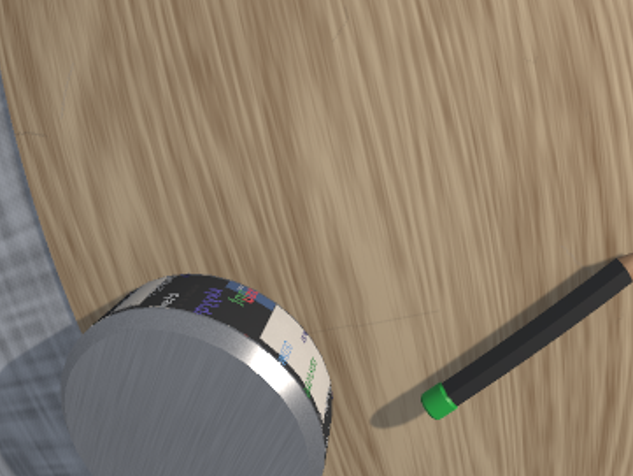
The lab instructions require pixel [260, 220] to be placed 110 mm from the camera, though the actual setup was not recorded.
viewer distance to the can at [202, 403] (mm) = 125
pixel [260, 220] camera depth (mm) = 147
